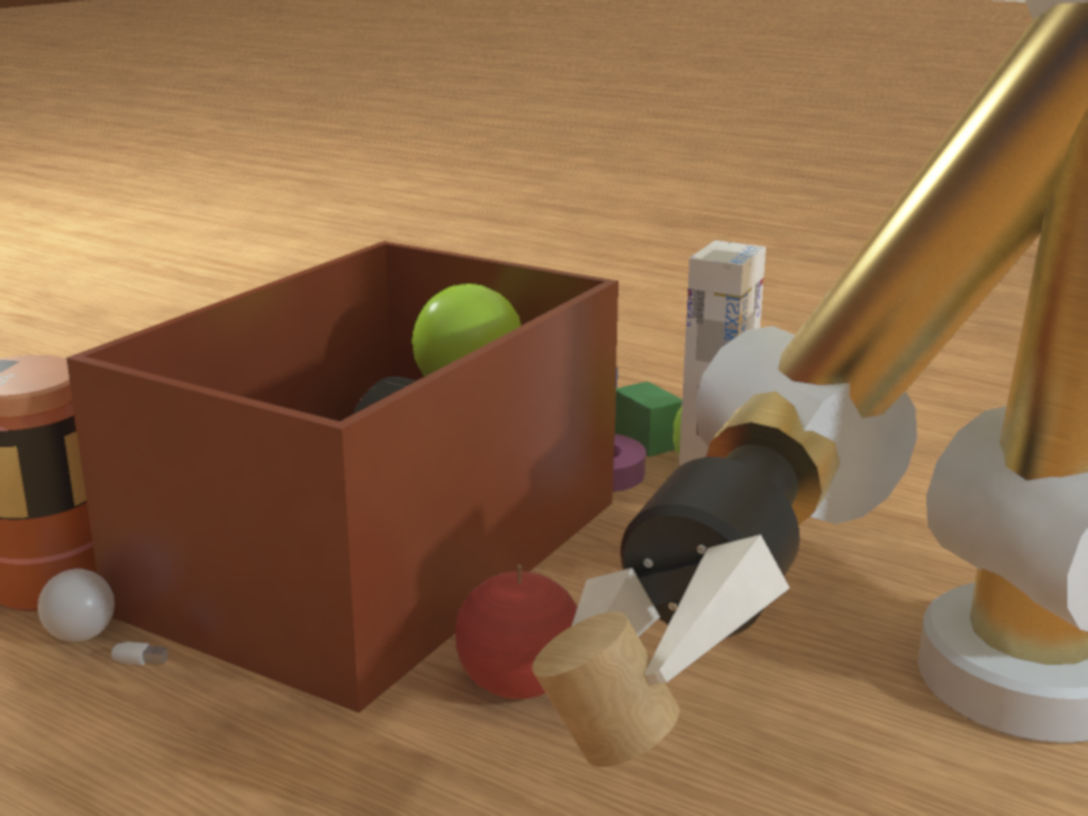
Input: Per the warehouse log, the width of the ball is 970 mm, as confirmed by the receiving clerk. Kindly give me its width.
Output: 970 mm can't be right. It looks like about 42 mm.
